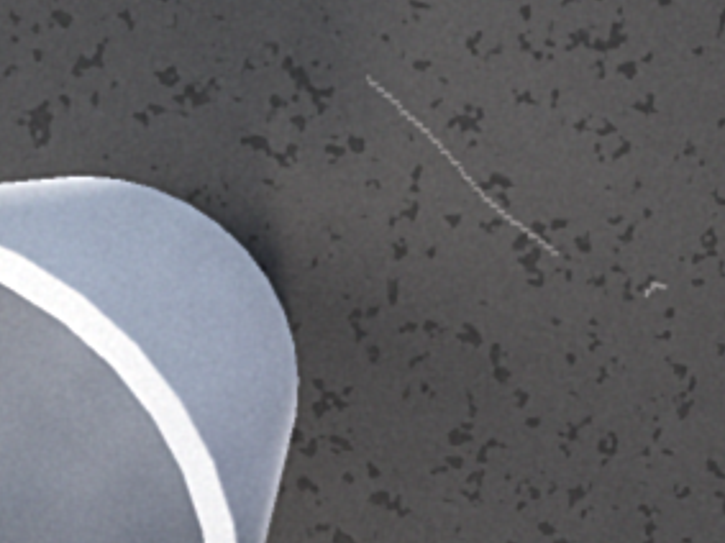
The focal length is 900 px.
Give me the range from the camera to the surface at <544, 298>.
~17.1 cm
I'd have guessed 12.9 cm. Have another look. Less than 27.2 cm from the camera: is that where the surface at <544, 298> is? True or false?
true
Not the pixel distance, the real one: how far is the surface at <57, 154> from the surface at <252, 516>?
~9.3 cm
